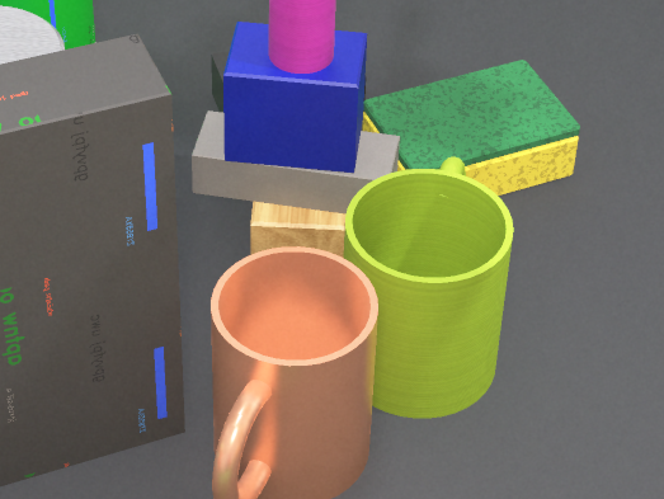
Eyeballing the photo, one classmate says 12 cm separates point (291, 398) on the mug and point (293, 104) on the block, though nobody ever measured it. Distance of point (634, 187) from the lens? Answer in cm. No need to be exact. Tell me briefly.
Relative to the camera, point (634, 187) sits at a depth of 89 cm.

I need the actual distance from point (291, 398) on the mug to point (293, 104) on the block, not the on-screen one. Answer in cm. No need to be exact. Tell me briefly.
From point (291, 398) on the mug to point (293, 104) on the block it is 16 cm.

